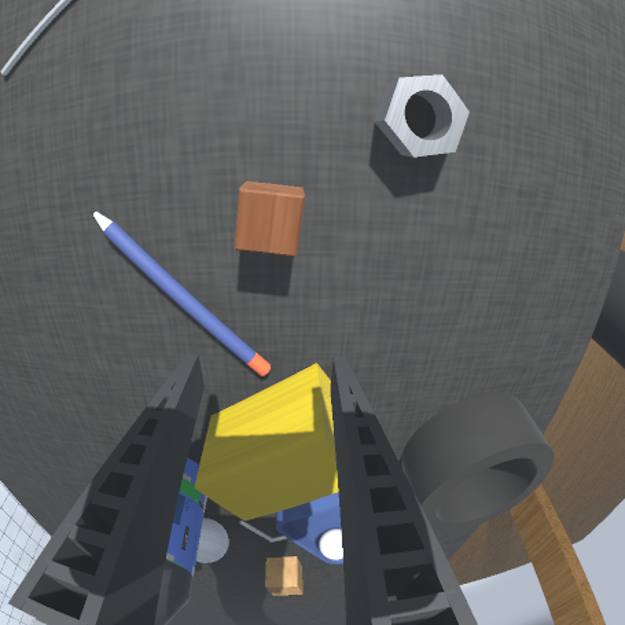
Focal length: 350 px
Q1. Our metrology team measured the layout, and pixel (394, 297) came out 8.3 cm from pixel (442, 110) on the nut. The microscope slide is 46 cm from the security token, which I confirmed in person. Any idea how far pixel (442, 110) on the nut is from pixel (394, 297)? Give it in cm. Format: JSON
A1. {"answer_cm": 8.3}

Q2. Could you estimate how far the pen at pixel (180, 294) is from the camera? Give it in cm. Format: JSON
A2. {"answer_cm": 14}

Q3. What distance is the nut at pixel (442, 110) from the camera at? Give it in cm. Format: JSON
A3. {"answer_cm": 10.9}

